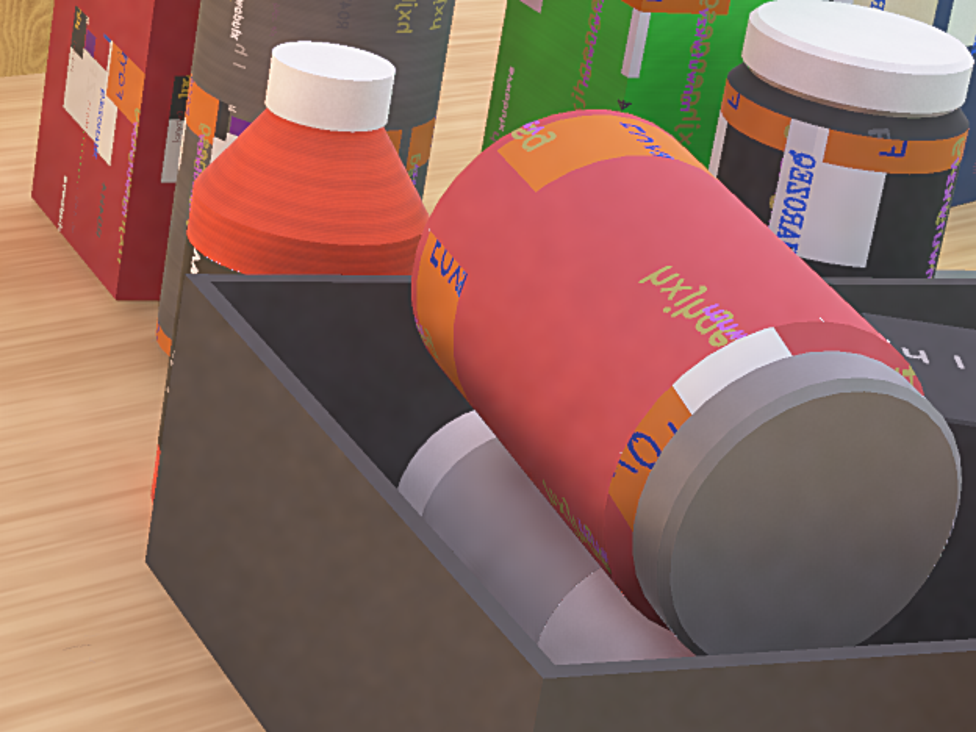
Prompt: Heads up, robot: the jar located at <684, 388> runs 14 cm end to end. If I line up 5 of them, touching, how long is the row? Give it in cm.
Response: 70

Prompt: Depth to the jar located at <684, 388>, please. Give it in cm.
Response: 60.6

